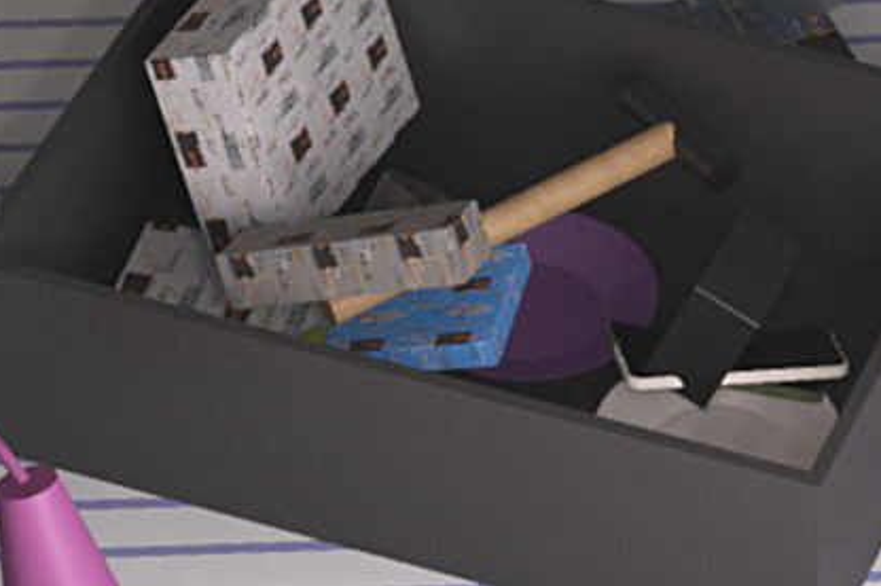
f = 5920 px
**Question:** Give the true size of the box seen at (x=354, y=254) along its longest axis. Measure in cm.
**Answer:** 18 cm.

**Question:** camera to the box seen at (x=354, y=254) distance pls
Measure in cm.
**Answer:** 385 cm.

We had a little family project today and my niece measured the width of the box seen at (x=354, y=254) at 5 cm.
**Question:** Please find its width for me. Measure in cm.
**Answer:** 5 cm.

